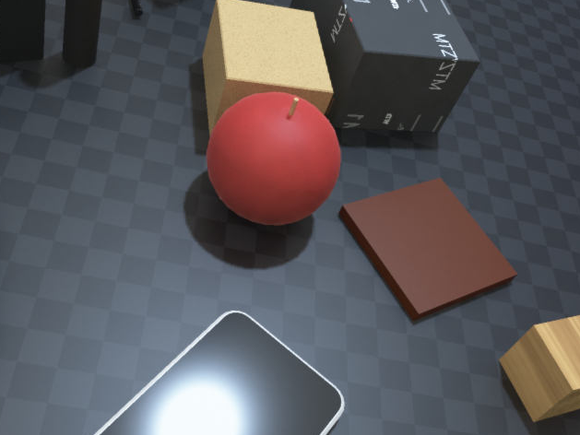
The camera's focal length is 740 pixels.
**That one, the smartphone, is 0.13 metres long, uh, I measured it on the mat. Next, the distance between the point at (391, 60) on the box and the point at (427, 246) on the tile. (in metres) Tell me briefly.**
I get 0.115 metres.

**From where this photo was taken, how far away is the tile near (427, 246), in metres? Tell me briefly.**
0.43 metres or so.

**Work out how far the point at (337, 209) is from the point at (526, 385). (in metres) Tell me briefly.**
Roughly 0.144 metres in a straight line.

